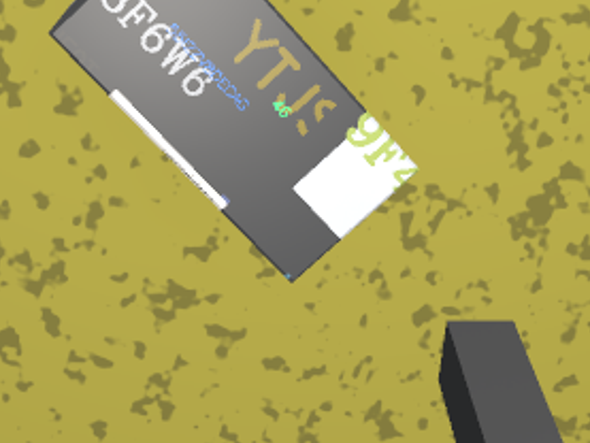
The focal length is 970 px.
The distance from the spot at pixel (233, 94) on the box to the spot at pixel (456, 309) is 0.149m.
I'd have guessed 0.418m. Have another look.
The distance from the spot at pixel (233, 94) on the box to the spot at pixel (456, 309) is 0.149m.
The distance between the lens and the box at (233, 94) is 0.215m.
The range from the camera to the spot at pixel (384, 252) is 0.325m.
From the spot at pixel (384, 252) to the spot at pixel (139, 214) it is 0.082m.
